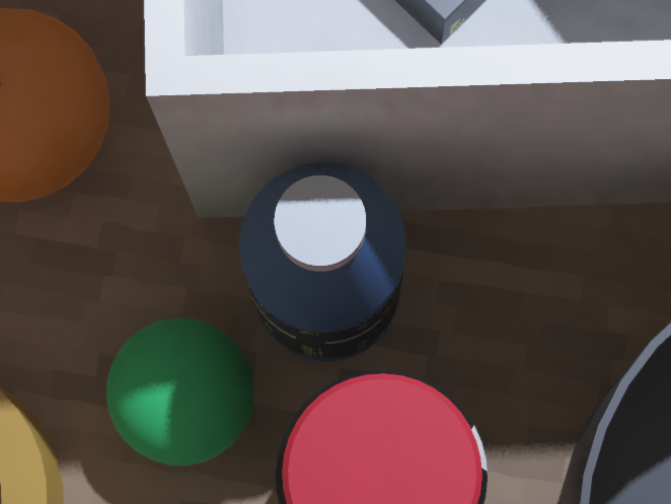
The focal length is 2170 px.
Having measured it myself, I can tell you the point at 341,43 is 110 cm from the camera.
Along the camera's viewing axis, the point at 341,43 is 110 cm out.
